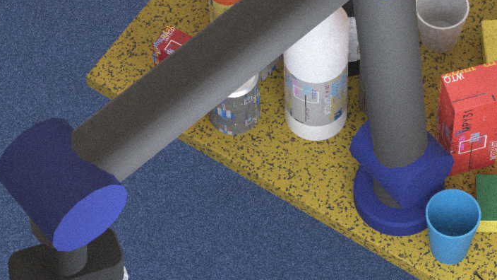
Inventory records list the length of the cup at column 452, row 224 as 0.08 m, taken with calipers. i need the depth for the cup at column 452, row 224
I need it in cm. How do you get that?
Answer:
Physical size ≈ 8.0 cm (your figure)
Edges: (453, 189), (453, 264)
Size in the image = 264 − 189 = 75 px
Focal length ≈ 2030 px
Depth = focal length × physical size / size in the image = 2030 × 8.0 / 75 = 216.5 cm
